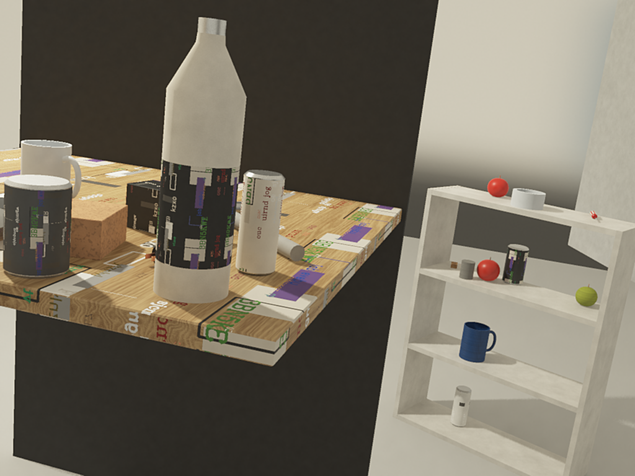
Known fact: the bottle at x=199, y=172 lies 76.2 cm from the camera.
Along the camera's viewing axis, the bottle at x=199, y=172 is 76.2 cm out.
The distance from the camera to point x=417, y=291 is 236.8 cm.
